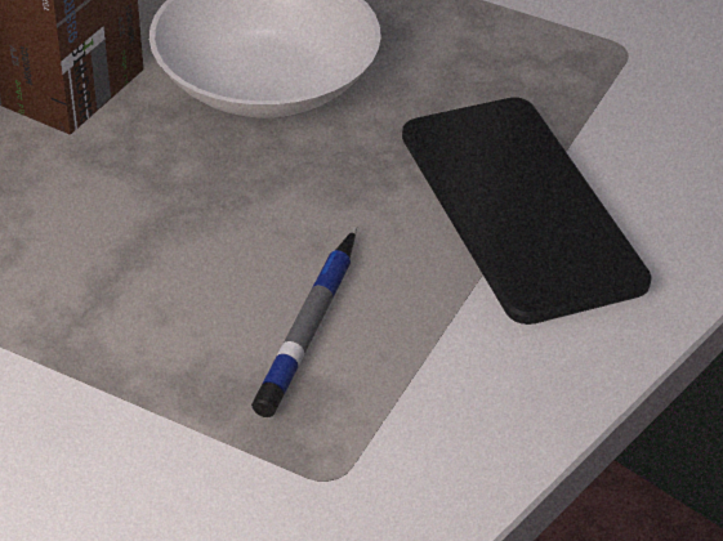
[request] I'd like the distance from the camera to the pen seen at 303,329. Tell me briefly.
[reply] Approximately 74.9 cm.
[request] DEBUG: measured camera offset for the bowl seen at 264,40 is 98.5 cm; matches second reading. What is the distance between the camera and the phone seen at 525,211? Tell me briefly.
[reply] Depth: 87.5 cm.
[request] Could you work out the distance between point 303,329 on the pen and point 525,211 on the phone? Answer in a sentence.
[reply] It comes to 14.6 cm.
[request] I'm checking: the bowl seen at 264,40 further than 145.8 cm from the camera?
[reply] no
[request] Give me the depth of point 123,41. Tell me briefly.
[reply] 93.6 cm.
